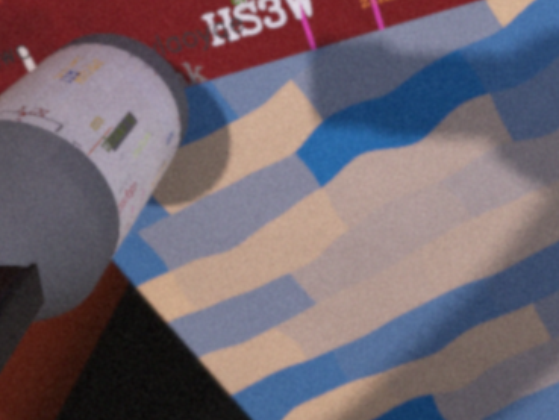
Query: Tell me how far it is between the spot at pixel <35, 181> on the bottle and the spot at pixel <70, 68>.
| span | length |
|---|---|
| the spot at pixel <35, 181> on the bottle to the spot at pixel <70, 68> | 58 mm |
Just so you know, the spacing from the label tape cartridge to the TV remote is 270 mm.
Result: 58 mm
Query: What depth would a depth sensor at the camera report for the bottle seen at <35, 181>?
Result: 189 mm
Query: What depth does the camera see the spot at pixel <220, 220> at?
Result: 296 mm
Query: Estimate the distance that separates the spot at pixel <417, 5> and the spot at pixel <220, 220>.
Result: 105 mm
